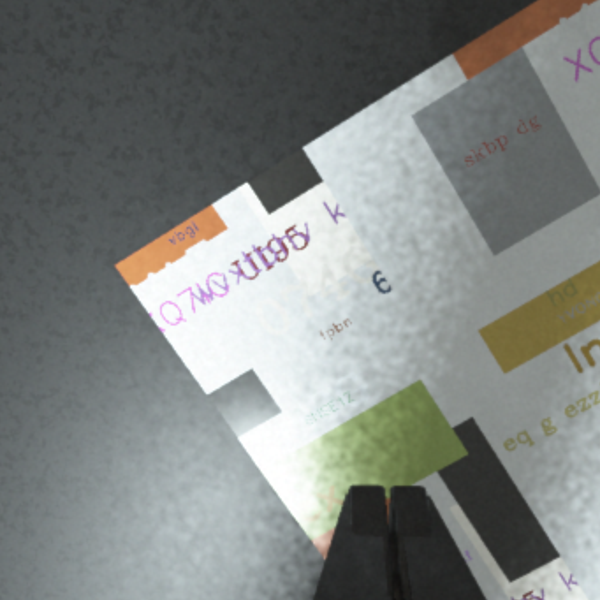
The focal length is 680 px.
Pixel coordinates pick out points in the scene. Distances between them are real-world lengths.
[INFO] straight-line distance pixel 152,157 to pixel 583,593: 0.248 m
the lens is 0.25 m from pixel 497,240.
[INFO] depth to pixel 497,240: 0.25 m
